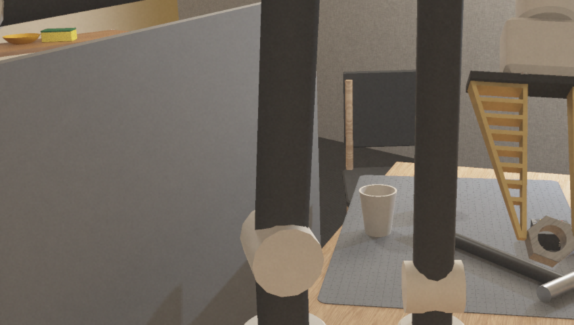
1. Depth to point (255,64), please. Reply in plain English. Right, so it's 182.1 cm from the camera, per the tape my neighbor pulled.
The range from the camera to point (255,64) is 182.1 cm.
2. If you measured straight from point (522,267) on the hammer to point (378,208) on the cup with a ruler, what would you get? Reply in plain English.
A string stretched from point (522,267) on the hammer to point (378,208) on the cup would measure 33.5 cm.
